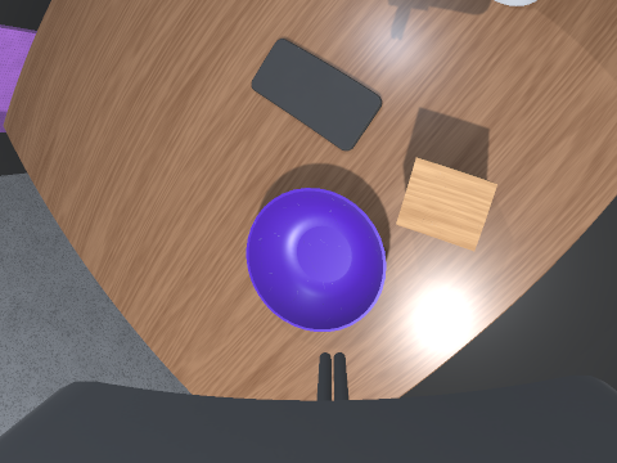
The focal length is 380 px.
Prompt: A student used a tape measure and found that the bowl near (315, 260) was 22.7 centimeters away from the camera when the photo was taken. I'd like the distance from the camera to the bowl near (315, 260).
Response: That's 22.7 centimeters.

